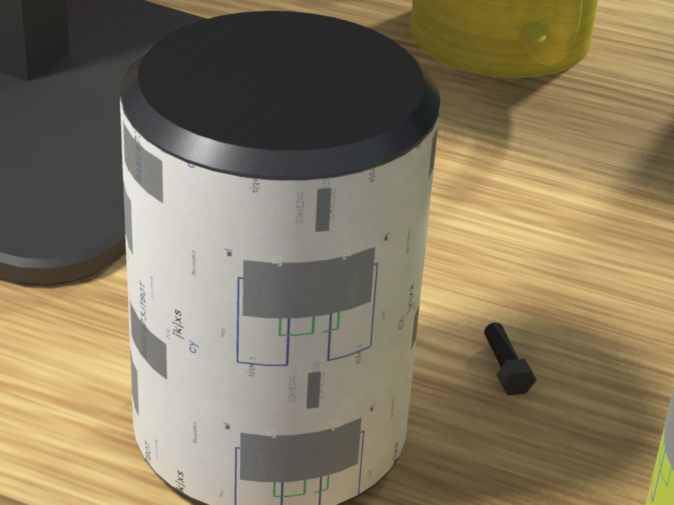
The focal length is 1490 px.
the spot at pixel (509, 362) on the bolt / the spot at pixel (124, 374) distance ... 109 mm
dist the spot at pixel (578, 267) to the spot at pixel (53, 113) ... 189 mm
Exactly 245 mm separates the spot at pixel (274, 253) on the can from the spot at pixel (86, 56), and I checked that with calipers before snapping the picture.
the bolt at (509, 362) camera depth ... 413 mm
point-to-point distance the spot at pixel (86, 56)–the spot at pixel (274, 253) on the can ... 245 mm
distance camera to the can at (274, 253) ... 321 mm
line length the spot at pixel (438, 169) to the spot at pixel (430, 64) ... 75 mm
